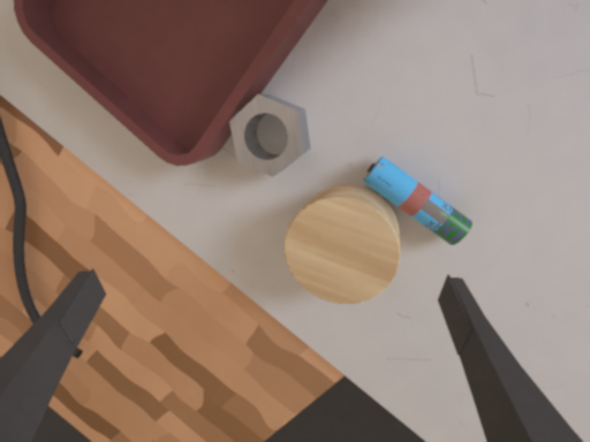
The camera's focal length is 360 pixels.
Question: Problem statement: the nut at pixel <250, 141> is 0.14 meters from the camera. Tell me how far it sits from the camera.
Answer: No need to estimate: it's 0.14 meters.

